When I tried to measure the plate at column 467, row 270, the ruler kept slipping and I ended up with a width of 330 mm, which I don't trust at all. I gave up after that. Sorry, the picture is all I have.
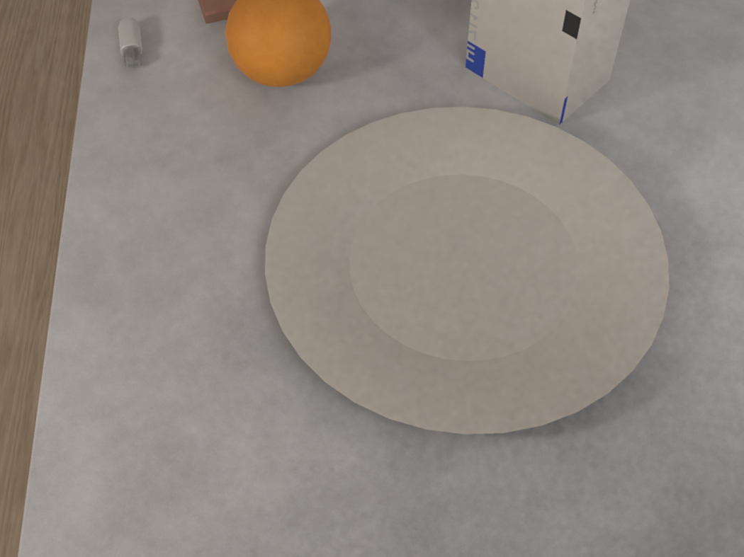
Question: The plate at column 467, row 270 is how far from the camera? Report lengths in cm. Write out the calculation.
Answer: Actual size ≈ 26.6 cm
Edges: (265, 270), (668, 270)
Apparent size = 668 - 265 = 403 px
Focal length ≈ 1030 px
Depth = focal length × actual size / apparent size = 1030 × 26.6 / 403 = 68.0 cm
